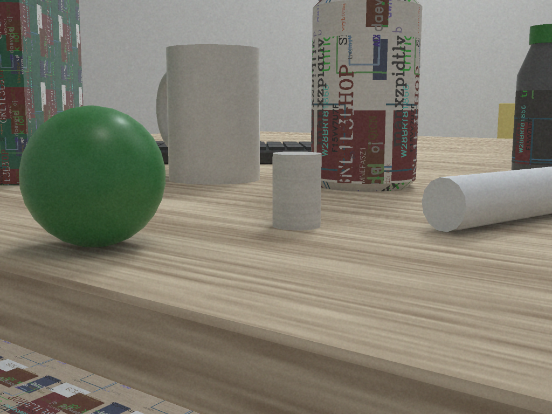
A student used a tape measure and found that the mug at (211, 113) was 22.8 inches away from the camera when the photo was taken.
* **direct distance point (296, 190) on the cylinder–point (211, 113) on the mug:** 9.3 inches
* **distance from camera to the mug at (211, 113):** 22.8 inches
